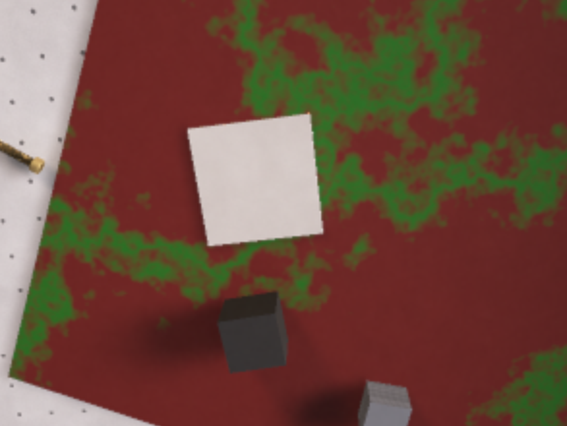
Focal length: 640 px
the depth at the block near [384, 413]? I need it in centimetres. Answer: 38.9 centimeters
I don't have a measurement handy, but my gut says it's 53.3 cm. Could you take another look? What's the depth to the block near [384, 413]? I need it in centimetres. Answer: 38.9 centimeters
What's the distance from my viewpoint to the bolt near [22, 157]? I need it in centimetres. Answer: 37.9 centimeters
